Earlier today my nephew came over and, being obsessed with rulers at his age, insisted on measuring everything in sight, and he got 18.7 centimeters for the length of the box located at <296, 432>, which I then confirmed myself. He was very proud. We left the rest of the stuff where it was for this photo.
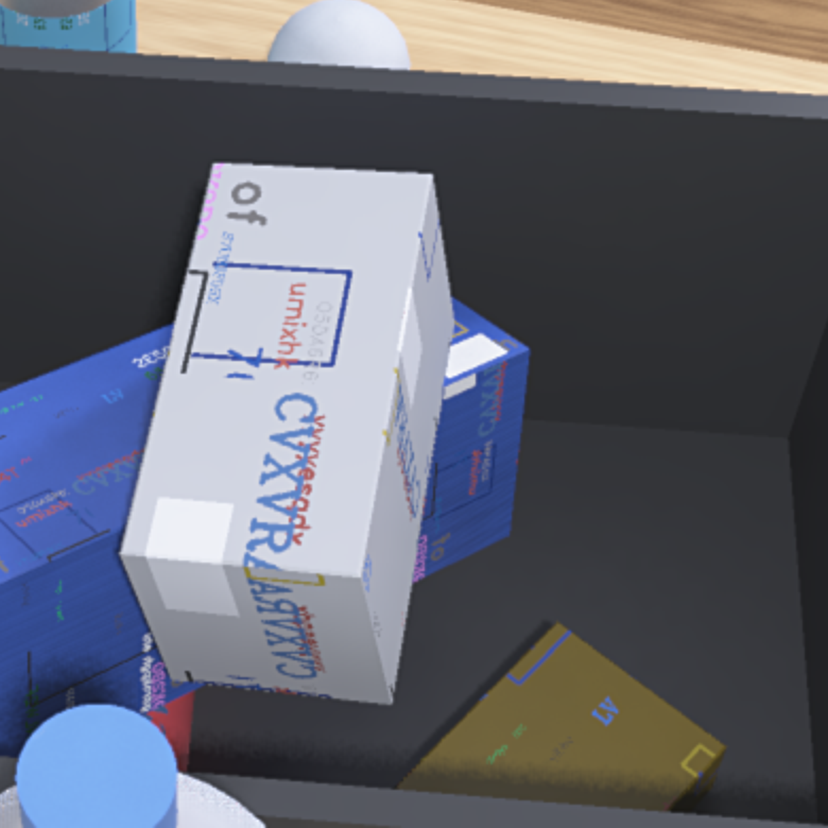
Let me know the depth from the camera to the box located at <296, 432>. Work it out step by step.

Real size ≈ 18.7 cm (your figure)
Edge pixels: (246, 685), (331, 170)
Size in pixels = √((331 - 246)² + (685 - 170)²) = 522 px
Focal length ≈ 2390 px
Distance = focal length · real size / size in pixels = 2390 · 18.7 / 522 = 85.6 cm
